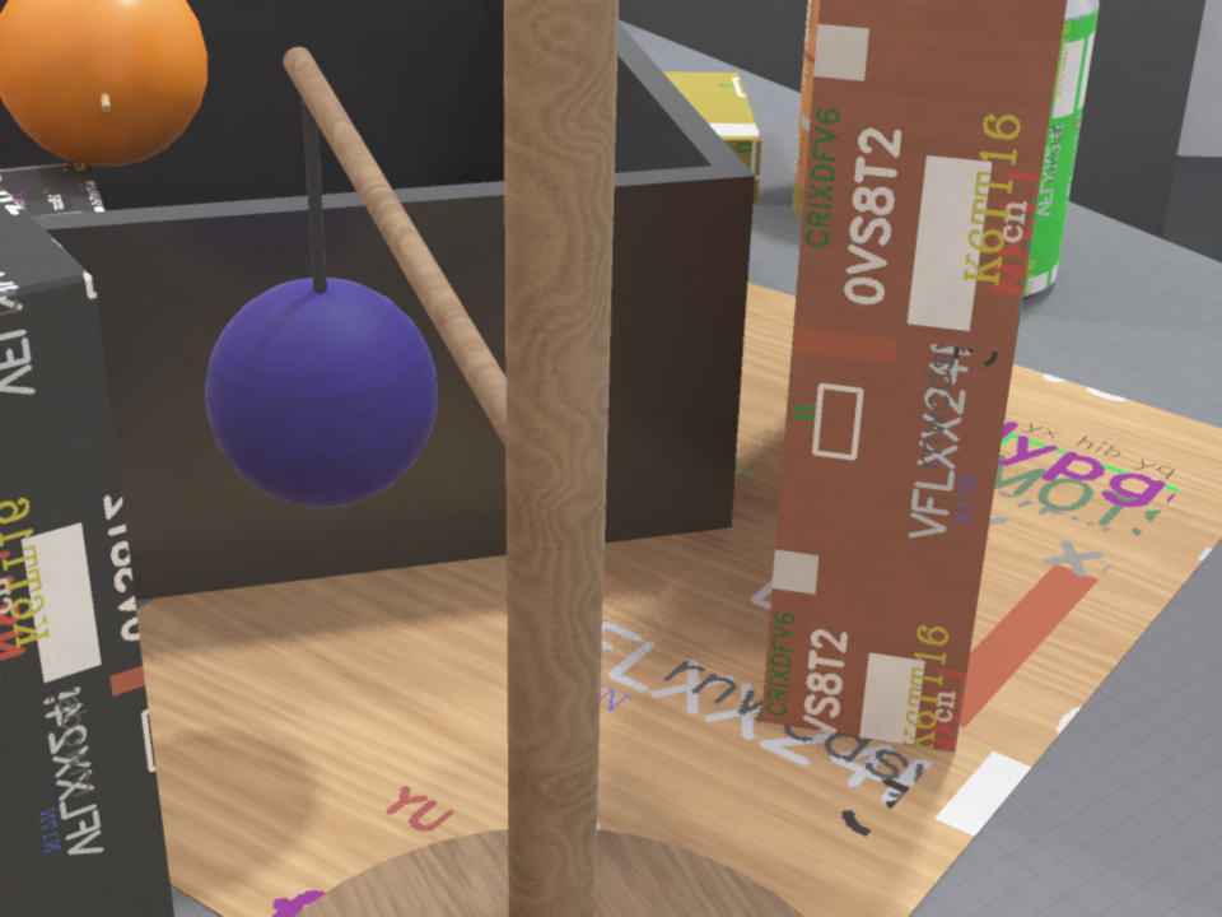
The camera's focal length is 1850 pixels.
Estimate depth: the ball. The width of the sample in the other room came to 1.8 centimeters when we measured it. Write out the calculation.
Real size ≈ 5.5 cm
Edge pixels: (205, 392), (435, 392)
Size in pixels = 435 − 205 = 230 px
Distance = focal length × real size / size in pixels = 1850 × 5.5 / 230 = 44.2 cm
